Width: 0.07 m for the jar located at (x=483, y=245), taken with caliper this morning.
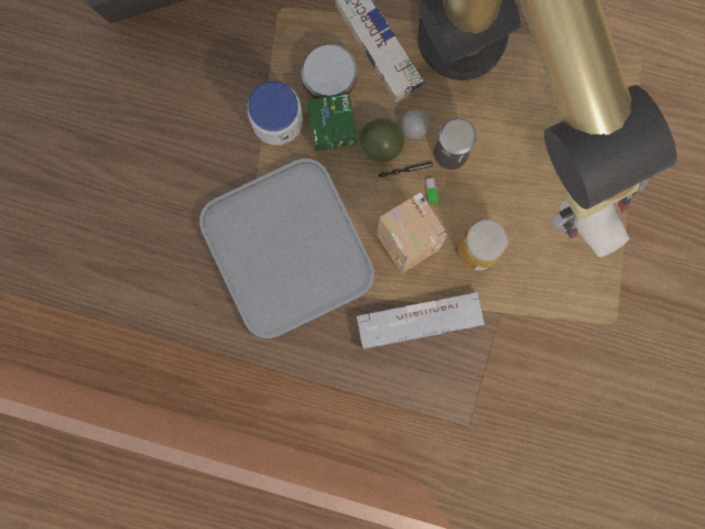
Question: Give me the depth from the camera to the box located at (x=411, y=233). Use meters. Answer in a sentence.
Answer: That's 1.98 m.

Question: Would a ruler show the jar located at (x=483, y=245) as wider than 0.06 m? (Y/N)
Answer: Y

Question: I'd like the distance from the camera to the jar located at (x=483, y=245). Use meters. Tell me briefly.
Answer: 2.05 m from the camera.

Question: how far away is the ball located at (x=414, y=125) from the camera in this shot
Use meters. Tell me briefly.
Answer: Depth: 2.17 m.

